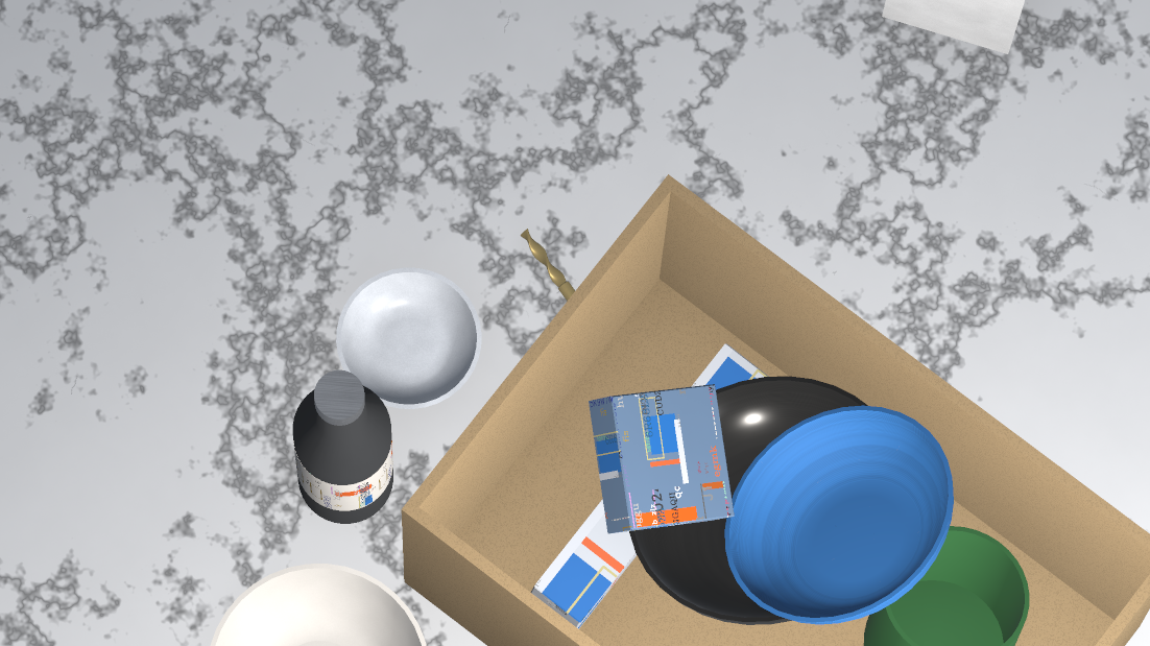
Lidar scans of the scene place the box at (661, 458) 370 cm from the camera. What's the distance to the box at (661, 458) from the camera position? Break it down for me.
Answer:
Distance from the camera = 370.0 cm (as stated)
Answer: 370.0 cm
